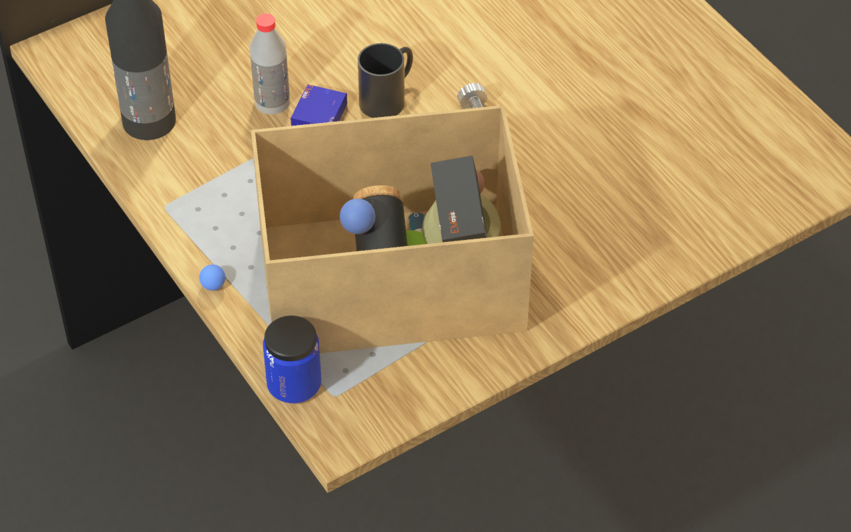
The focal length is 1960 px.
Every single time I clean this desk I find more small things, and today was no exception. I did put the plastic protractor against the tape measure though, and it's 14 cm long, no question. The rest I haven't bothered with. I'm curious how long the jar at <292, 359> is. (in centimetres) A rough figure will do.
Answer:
Estimated 13 cm.
